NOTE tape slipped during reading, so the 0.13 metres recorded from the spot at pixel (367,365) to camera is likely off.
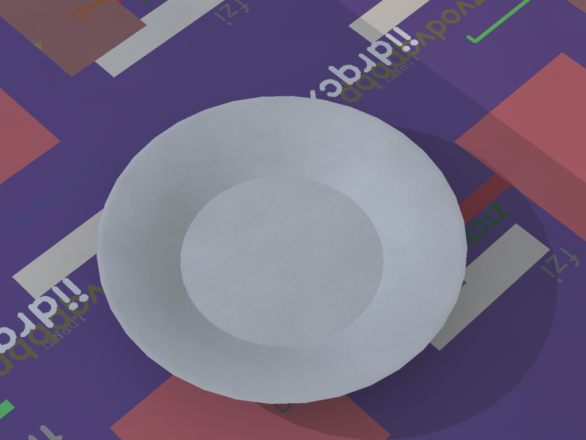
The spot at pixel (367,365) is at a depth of 0.566 metres.
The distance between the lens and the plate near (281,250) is 0.612 metres.
